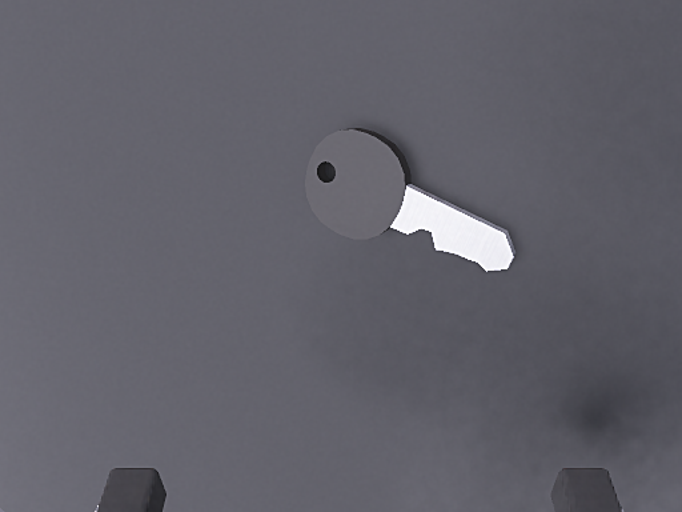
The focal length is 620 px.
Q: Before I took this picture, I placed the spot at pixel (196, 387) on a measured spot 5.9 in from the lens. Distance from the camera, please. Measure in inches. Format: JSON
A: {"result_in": 5.9}
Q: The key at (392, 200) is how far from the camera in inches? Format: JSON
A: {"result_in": 4.4}
